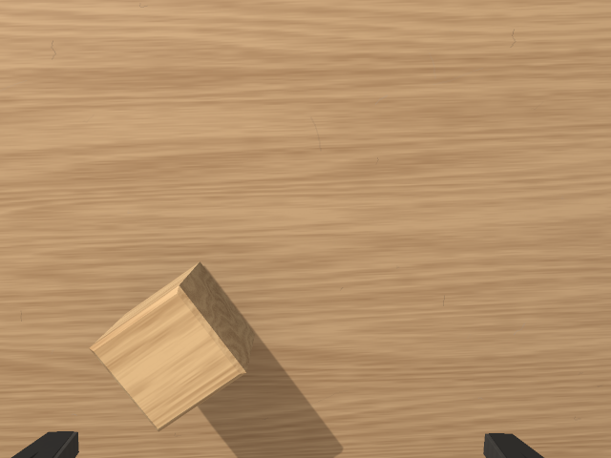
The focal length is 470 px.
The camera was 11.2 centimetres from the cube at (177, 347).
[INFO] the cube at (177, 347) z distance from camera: 11.2 centimetres
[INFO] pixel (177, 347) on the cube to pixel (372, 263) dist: 6 centimetres
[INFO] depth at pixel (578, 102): 13.2 centimetres
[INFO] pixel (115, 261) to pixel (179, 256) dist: 1.9 centimetres
